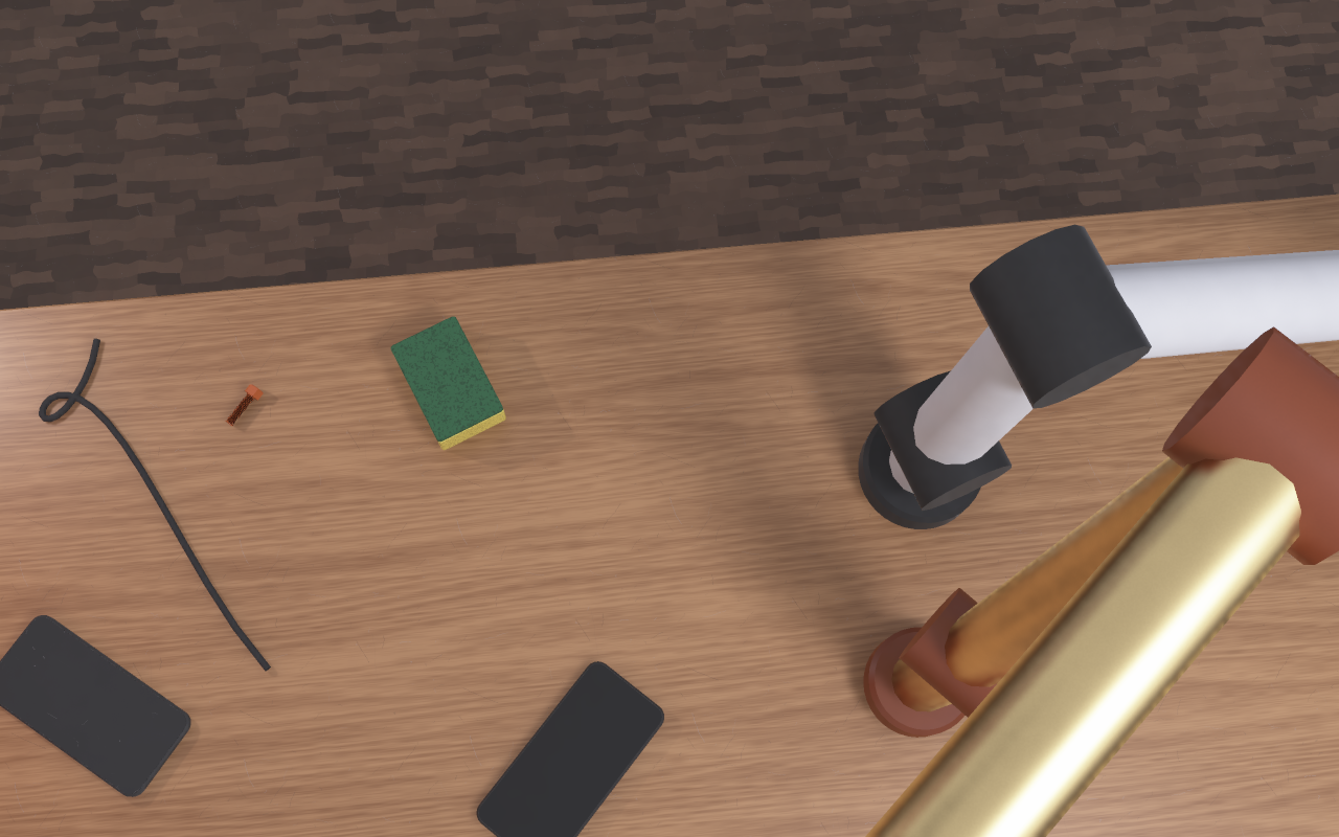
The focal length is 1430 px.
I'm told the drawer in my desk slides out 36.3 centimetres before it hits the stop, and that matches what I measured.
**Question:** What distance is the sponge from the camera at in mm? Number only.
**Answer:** 1180

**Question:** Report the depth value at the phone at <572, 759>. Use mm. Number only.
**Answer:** 1126

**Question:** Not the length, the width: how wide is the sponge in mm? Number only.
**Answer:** 58

